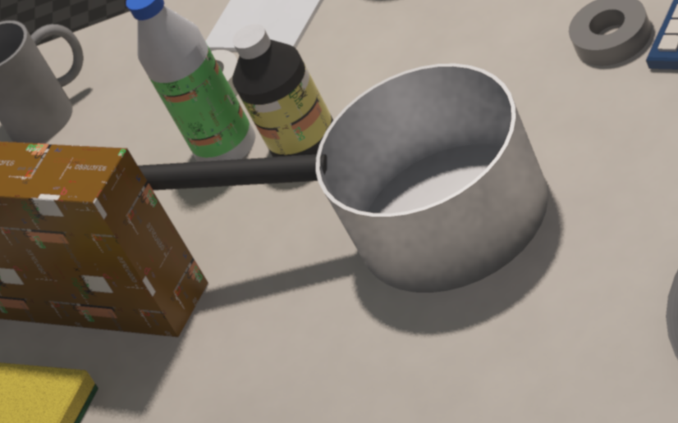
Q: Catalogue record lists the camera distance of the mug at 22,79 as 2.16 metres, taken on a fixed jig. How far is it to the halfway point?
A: Going by the figure you gave, it's 1.08 metres.
